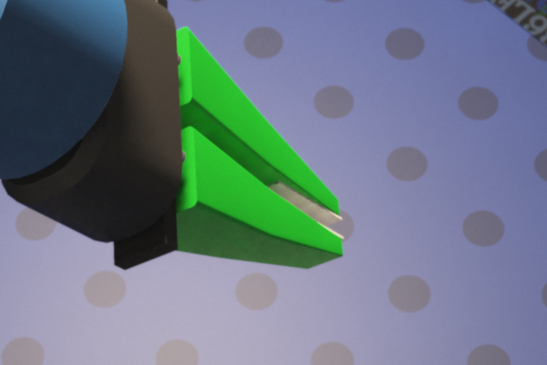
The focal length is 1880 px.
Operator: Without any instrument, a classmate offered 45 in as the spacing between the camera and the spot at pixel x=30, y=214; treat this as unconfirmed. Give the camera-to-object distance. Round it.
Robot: 37 in
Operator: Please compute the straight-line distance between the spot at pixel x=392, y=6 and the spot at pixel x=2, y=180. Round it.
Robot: 19 in
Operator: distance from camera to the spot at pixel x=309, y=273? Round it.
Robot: 36 in
